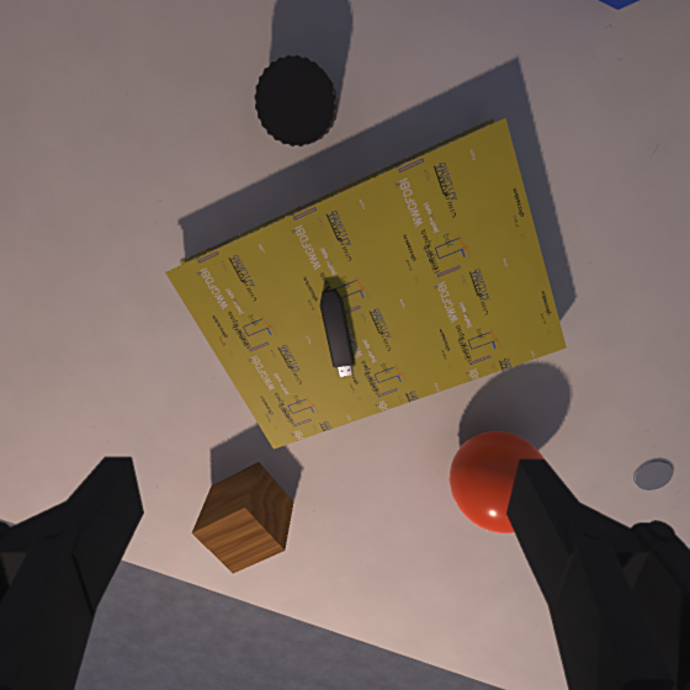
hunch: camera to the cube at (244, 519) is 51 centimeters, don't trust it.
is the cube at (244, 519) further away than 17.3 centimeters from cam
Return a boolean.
true
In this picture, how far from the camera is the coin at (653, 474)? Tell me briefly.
29.7 centimeters.
